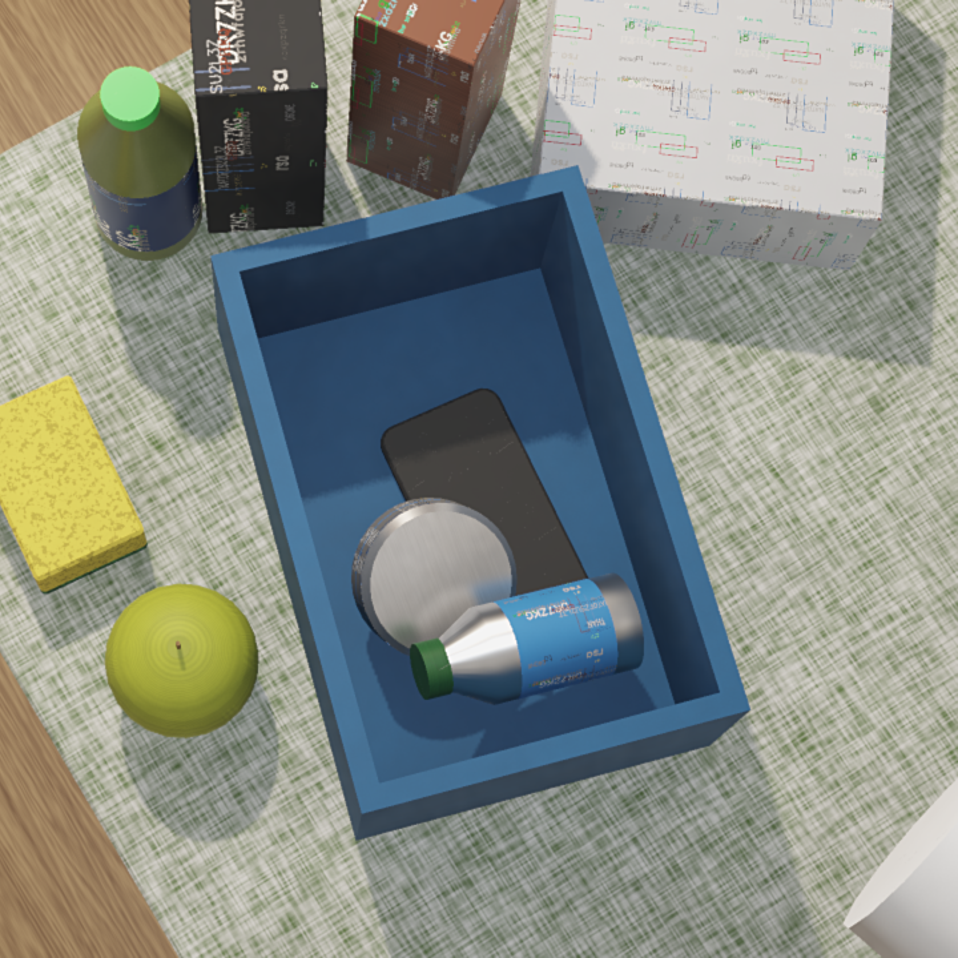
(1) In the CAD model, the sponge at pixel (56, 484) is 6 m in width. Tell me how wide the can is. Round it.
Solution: Around 9 cm.
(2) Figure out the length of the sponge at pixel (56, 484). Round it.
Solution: Around 10 cm.
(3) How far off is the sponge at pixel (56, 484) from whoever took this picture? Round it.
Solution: Around 128 cm.
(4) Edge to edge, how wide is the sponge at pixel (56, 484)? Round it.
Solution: 6 m can't be right. It looks like about 6 cm.
